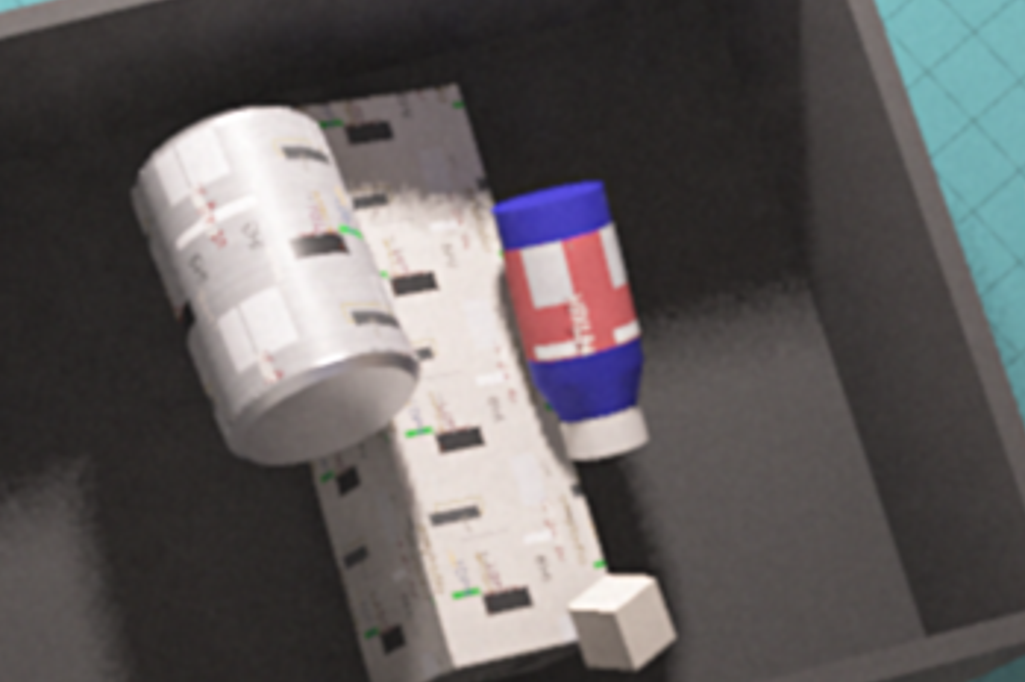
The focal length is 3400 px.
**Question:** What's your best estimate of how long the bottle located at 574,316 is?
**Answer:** 0.1 meters.

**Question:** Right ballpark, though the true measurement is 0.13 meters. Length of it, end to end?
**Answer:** 0.13 meters.

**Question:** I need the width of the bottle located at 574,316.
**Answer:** 0.05 meters.

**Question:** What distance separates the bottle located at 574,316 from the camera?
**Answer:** 1.62 meters.

